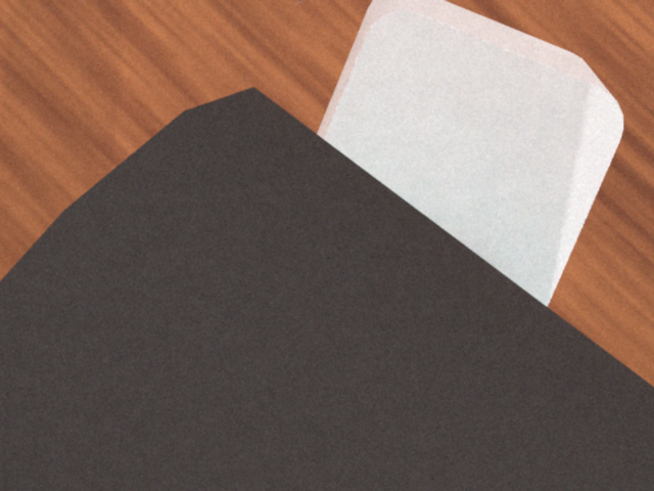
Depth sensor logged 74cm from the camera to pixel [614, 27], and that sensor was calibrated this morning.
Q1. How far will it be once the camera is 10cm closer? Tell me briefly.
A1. It works out to 64cm.

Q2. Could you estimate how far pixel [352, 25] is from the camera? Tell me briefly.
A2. The depth is 73.1cm.

